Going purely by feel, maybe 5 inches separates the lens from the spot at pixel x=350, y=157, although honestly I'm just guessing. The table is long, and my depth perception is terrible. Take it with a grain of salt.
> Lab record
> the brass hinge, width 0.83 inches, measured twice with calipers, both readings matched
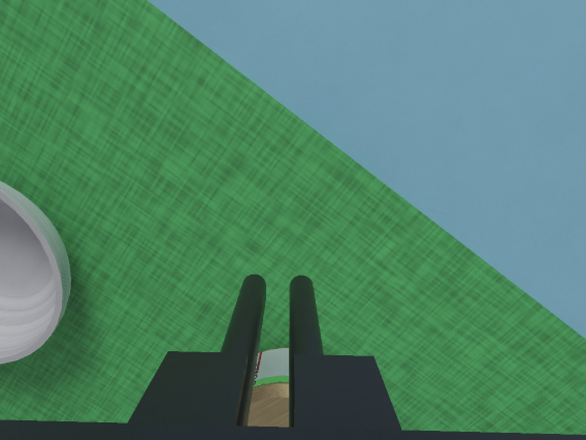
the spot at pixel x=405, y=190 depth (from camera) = 7 inches
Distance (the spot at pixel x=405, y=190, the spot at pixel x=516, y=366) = 4 inches
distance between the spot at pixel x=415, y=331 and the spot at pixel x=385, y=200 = 3 inches
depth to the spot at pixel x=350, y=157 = 7 inches
